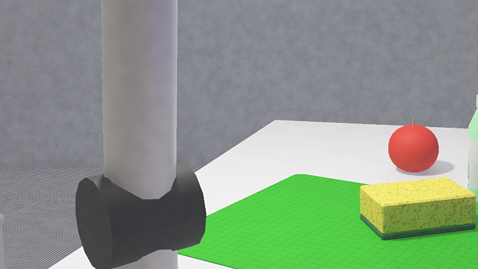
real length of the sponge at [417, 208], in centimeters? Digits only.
12.3

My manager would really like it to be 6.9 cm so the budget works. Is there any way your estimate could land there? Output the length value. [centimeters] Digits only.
12.3

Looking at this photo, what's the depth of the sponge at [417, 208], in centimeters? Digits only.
74.6

